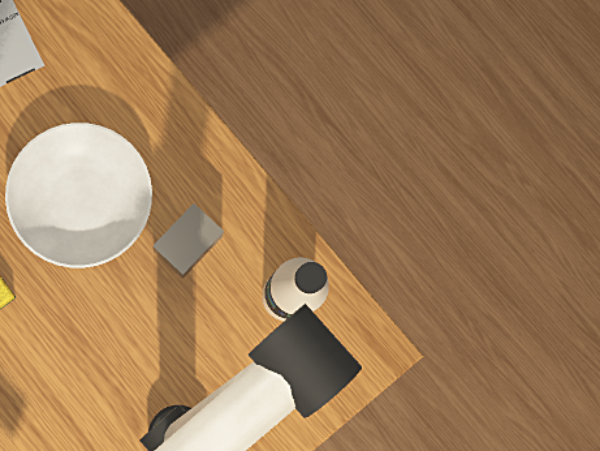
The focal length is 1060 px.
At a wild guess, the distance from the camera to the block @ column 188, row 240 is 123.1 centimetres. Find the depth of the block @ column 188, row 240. Close to 121.1 centimetres.
